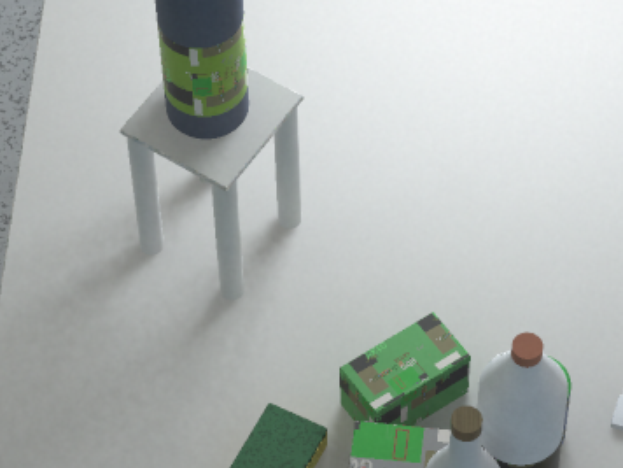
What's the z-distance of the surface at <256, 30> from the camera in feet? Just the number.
10.4
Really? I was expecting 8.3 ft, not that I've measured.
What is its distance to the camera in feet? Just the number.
10.4
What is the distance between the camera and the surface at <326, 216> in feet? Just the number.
10
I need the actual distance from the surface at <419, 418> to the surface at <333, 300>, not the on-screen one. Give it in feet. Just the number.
0.6
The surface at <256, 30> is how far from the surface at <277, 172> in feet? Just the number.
1
